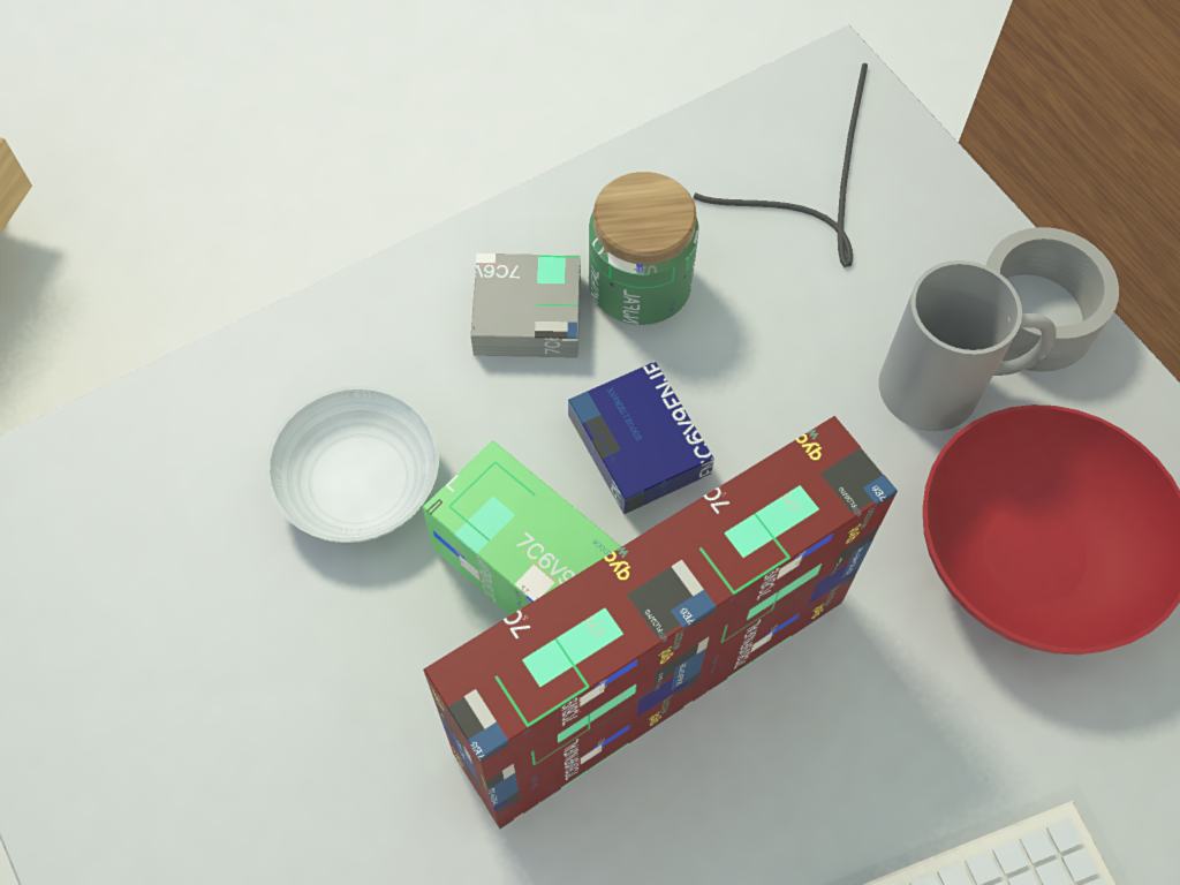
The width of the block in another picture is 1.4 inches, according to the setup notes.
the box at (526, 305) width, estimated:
3.1 inches
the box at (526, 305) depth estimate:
39.3 inches
